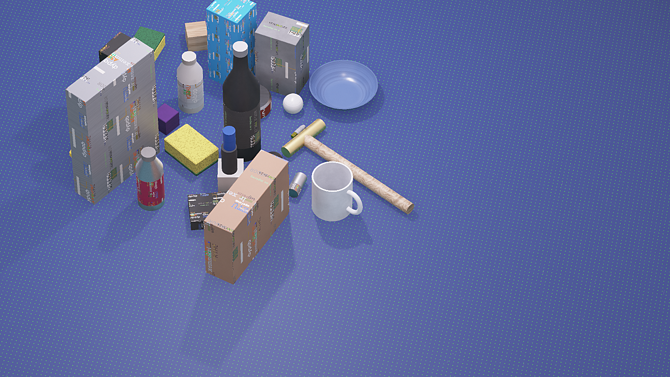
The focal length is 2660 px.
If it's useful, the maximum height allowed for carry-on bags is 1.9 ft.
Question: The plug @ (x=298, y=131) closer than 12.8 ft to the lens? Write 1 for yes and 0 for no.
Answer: 0

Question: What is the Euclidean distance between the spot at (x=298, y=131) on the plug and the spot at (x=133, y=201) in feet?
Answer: 1.3 ft

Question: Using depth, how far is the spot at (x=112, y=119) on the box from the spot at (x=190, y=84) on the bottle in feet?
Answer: 0.9 ft

